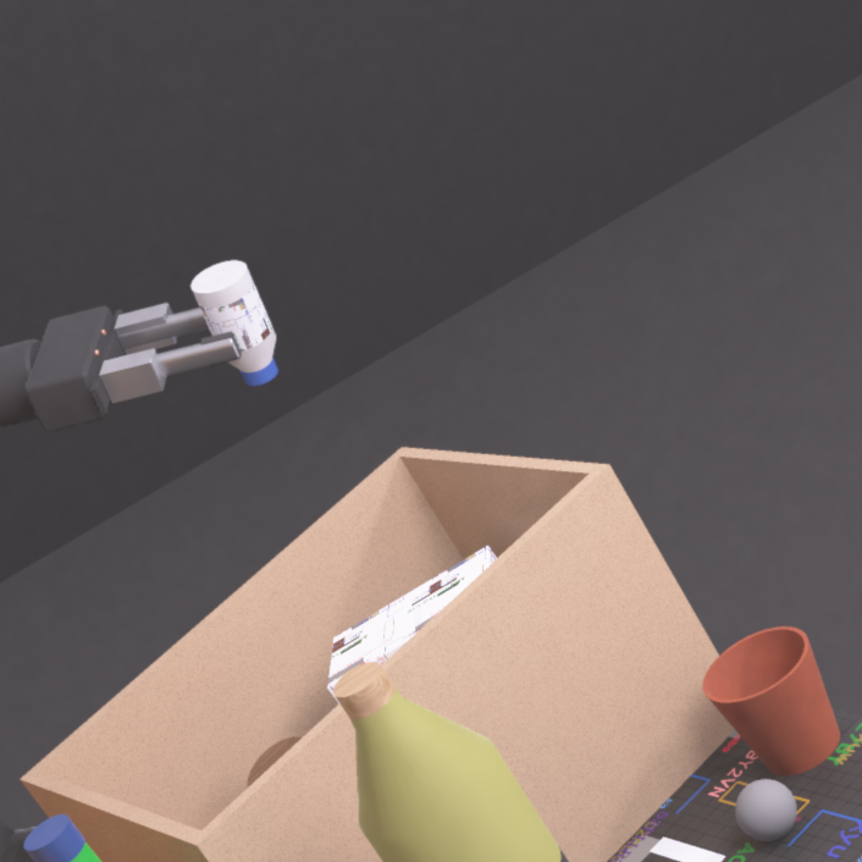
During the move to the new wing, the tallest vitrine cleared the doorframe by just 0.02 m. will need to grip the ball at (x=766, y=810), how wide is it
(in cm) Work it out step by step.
Depth ≈ 156.5 cm
Edges: (744, 788), (787, 831)
Size in the image = √((787 - 744)² + (831 - 788)²) = 61 px
Focal length ≈ 2440 px
Real size = depth × size in the image / focal length = 156.5 × 61 / 2440 = 3.9 cm
